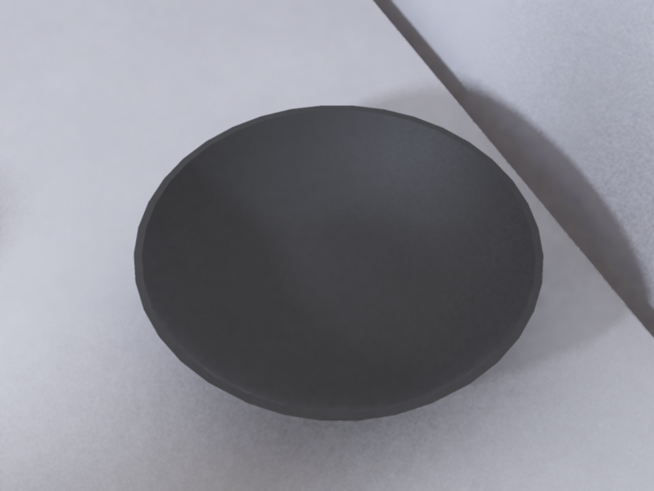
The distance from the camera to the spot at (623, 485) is 345mm.
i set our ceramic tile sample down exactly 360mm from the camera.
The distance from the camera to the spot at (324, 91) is 479mm.
